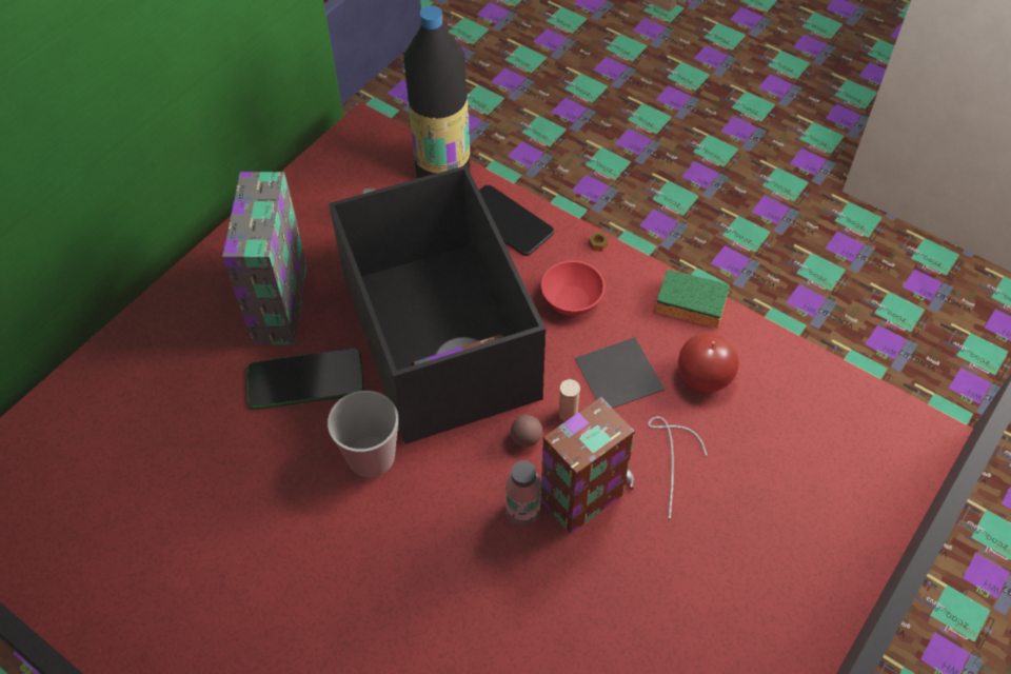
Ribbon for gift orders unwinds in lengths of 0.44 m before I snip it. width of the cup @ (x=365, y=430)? Around 0.09 m, I'd say.
